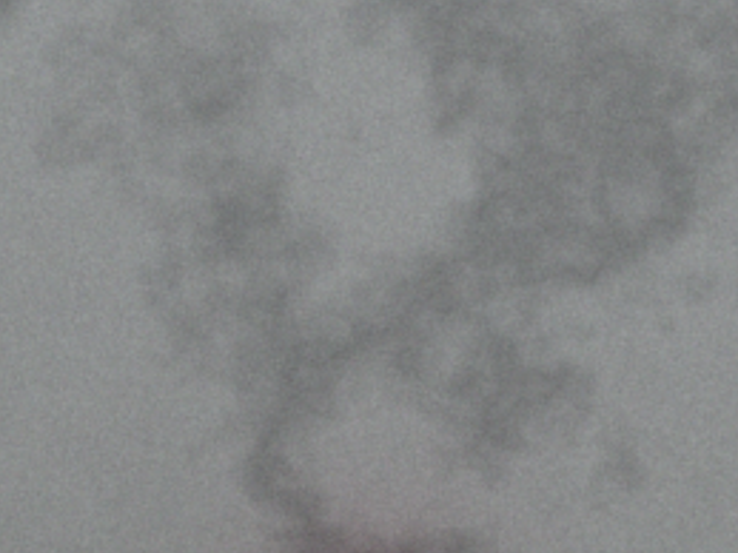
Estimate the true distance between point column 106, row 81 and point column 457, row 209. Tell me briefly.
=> Going straight from point column 106, row 81 to point column 457, row 209 covers 5.6 centimetres.
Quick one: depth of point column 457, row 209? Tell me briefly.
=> Measured from the camera, point column 457, row 209 is 13.7 centimetres away.
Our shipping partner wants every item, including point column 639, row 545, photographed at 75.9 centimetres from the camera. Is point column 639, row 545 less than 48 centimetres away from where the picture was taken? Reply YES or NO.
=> YES
